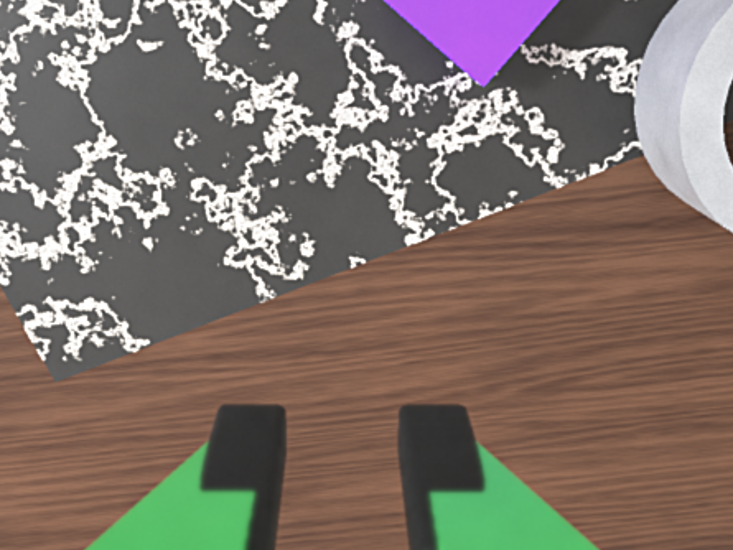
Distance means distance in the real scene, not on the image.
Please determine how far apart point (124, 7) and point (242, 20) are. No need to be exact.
around 5 centimetres
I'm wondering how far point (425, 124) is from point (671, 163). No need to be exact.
around 9 centimetres
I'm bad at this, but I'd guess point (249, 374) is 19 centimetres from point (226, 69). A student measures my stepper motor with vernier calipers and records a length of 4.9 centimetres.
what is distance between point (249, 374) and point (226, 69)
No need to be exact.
around 13 centimetres
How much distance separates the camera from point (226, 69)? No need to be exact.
around 33 centimetres
